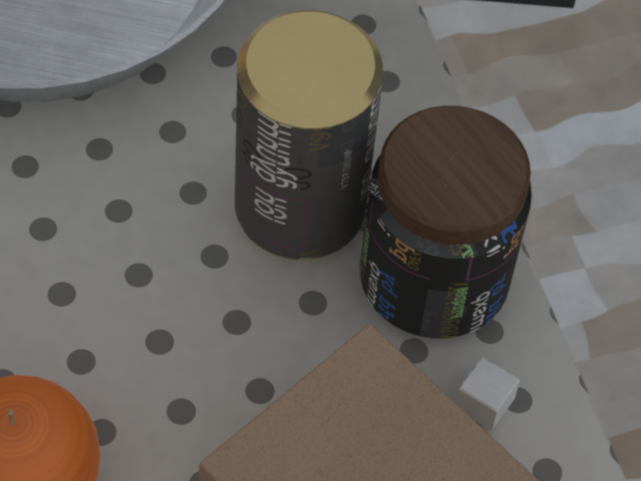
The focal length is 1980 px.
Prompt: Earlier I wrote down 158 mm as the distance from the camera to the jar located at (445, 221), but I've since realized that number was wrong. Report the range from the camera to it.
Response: 875 mm

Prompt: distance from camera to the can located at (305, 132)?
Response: 880 mm

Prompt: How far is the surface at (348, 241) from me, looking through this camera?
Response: 978 mm

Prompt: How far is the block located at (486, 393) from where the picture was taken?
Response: 921 mm

